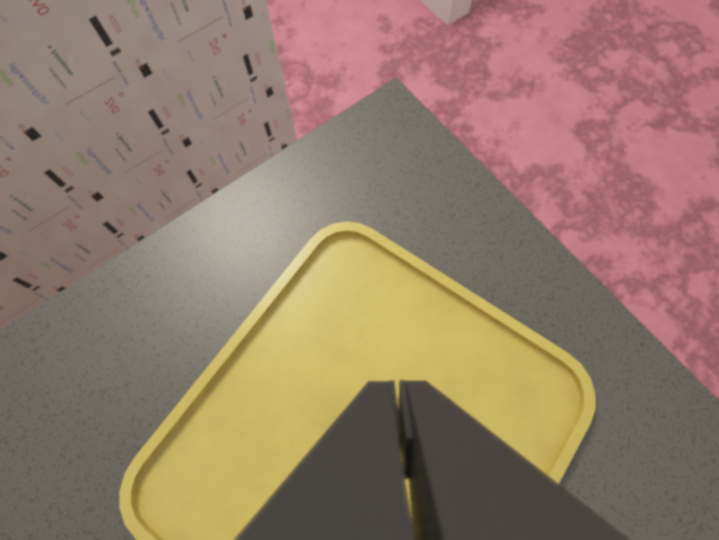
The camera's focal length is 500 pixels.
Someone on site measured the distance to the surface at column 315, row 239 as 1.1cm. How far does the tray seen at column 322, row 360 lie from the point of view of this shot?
About 37cm.
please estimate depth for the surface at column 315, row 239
That 1.1cm doesn't fit this picture. I'd estimate 40cm.
